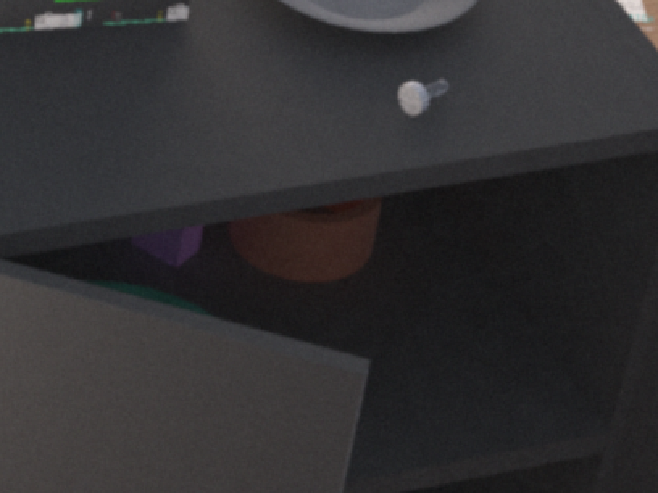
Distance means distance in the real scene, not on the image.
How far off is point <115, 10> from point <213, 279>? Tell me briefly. It comes to 0.28 meters.
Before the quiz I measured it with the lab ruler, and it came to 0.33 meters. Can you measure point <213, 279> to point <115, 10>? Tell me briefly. Straight line: 0.33 meters.
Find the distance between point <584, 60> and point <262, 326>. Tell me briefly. Straight line: 0.34 meters.
